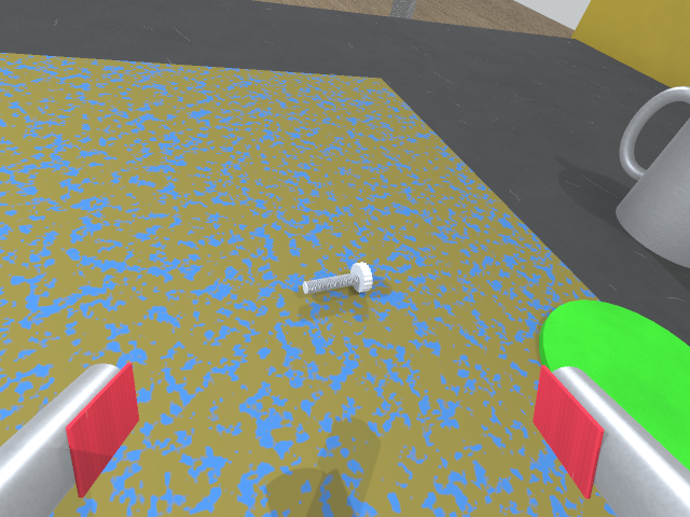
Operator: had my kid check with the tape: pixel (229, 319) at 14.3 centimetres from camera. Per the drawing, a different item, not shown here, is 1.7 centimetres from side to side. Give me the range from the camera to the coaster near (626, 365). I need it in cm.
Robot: 16.4
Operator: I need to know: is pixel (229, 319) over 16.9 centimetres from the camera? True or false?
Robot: false
